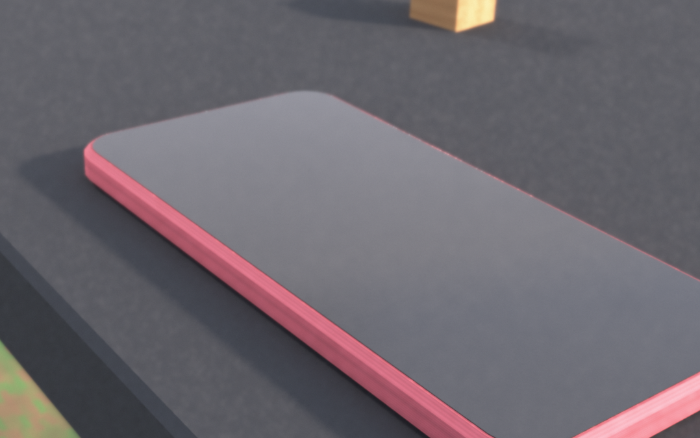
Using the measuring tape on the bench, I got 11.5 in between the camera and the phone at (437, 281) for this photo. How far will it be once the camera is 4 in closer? 7.5 in
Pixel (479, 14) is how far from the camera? 20.3 in
